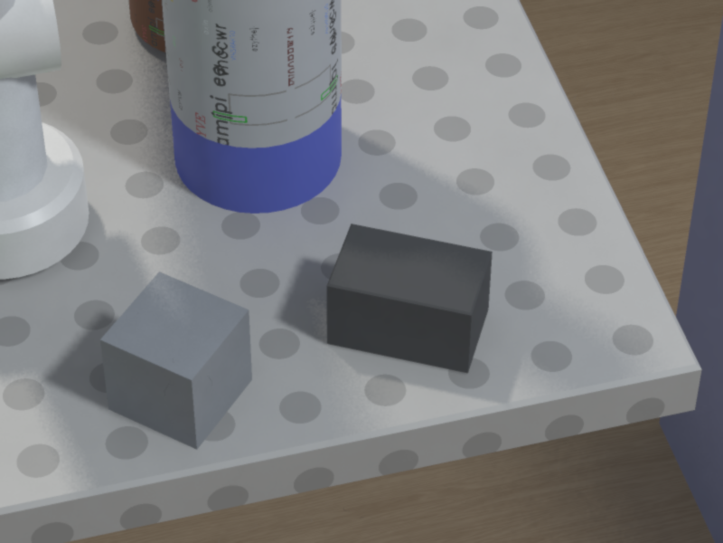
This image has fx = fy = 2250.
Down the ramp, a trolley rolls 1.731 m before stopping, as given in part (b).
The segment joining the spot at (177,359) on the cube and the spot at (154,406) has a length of 0.029 m.
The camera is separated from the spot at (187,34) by 0.936 m.
